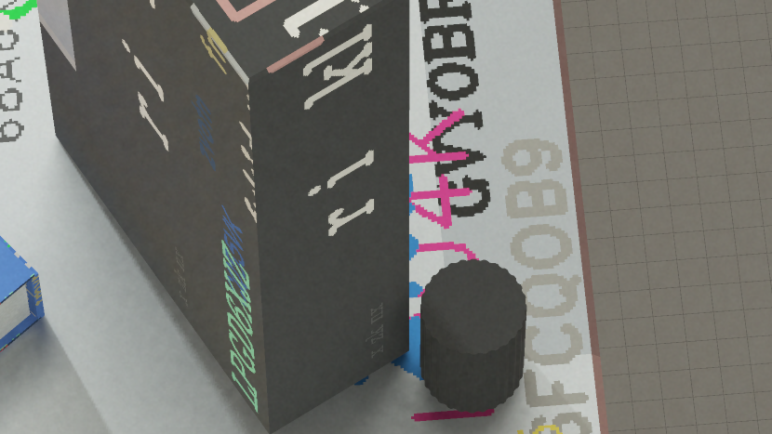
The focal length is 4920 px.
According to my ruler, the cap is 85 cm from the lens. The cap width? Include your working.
Distance ~ 85.0 cm (given)
Endpoints: (420, 335), (525, 335)
Size in pixels = 525 - 420 = 105 px
Physical size = distance * size in pixels / focal length = 85.0 * 105 / 4920 = 1.8 cm
